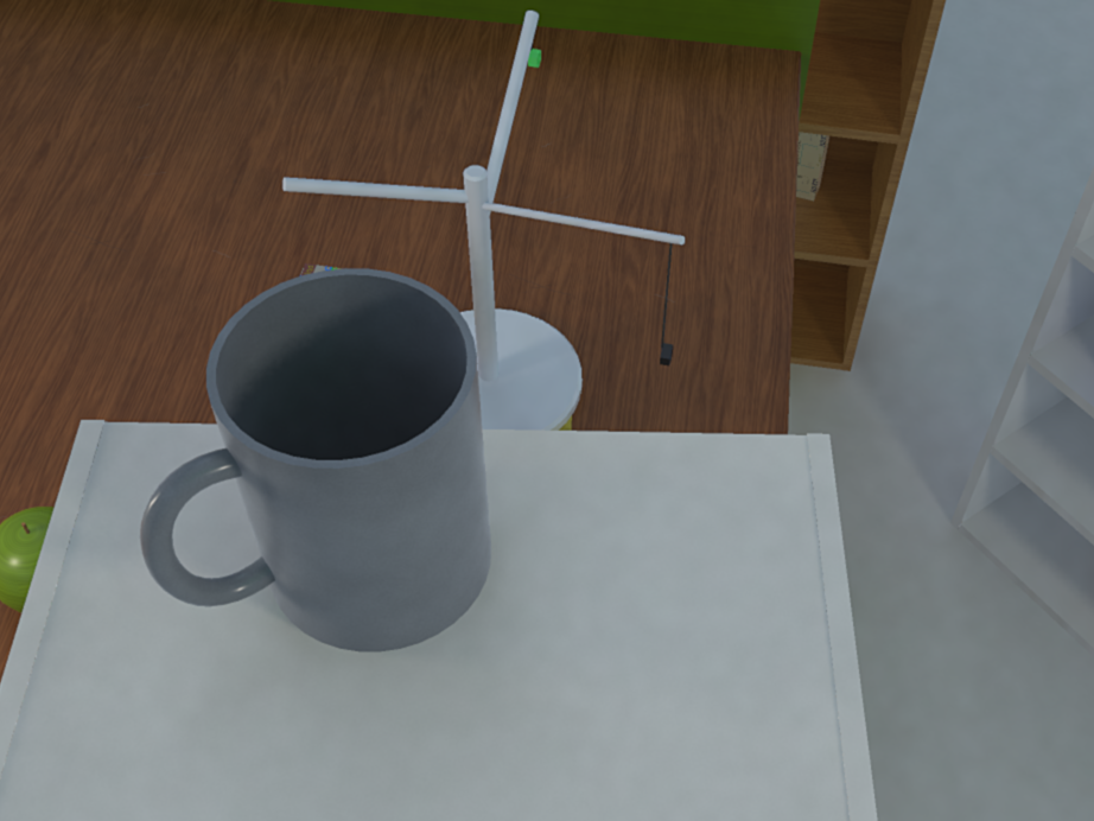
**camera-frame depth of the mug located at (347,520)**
424 millimeters.

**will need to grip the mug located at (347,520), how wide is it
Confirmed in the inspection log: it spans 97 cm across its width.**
About 97 millimeters, going by the photo. Is 97 cm a typo?

